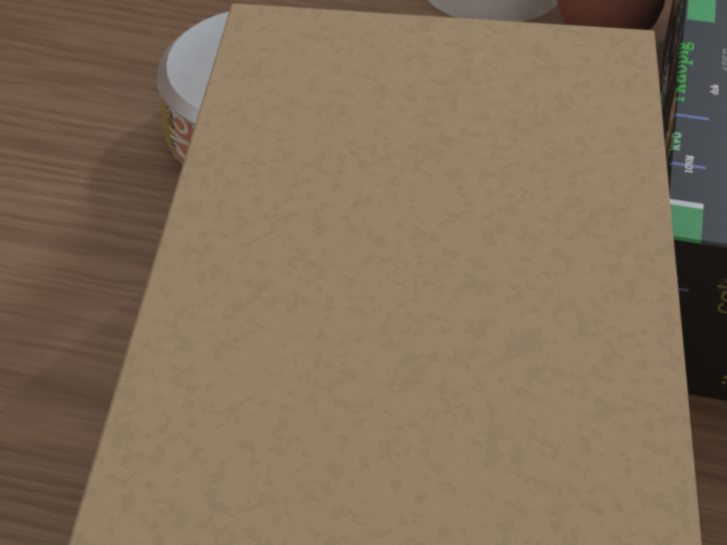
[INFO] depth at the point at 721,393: 451 millimetres
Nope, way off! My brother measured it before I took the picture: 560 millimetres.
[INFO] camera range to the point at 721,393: 560 millimetres
